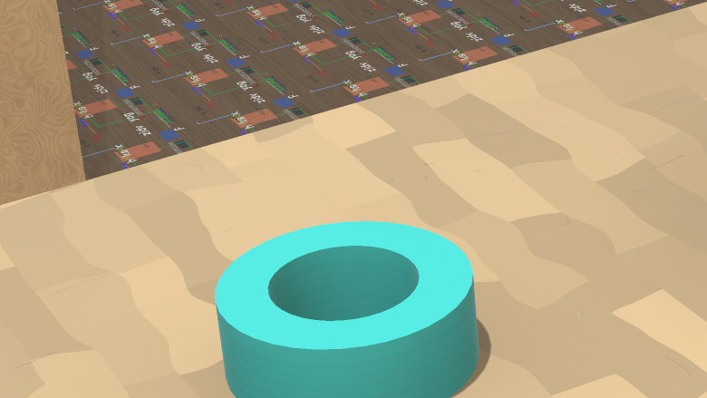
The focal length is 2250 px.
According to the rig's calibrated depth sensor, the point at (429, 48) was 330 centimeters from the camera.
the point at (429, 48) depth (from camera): 330 centimeters
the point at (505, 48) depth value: 327.4 centimeters
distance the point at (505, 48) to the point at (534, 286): 273.1 centimeters
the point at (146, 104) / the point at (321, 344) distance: 273.5 centimeters
